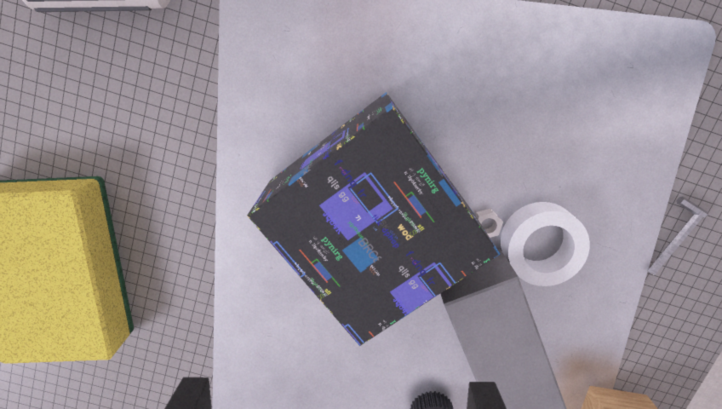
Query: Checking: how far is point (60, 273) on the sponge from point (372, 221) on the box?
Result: roughly 7.7 in
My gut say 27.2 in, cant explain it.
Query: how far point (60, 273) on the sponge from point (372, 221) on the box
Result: Just about 7.7 in.
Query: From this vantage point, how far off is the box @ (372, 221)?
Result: Close to 10.3 in.
